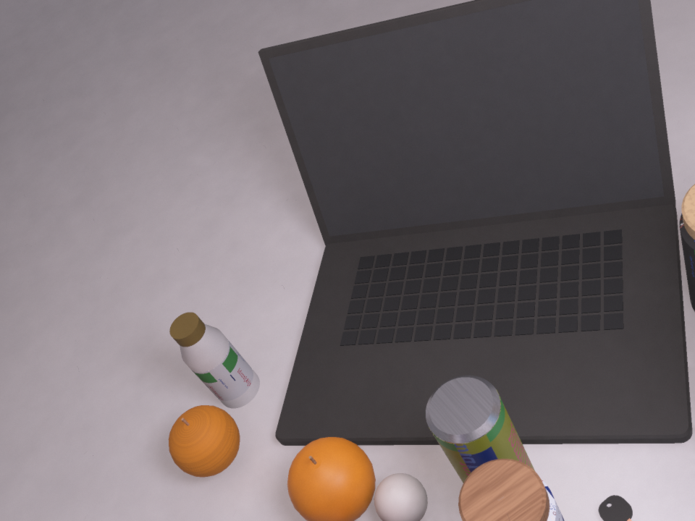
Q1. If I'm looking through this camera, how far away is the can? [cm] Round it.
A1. Approximately 55 cm.

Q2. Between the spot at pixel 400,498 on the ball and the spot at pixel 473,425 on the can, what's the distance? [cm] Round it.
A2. Approximately 13 cm.

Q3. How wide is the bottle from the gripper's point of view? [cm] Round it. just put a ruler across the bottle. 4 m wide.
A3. Roughly 4 cm. The 4 m figure must have the wrong number or unit.

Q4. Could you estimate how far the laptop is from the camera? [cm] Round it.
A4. Approximately 83 cm.

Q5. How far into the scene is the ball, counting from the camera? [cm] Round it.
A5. Approximately 65 cm.

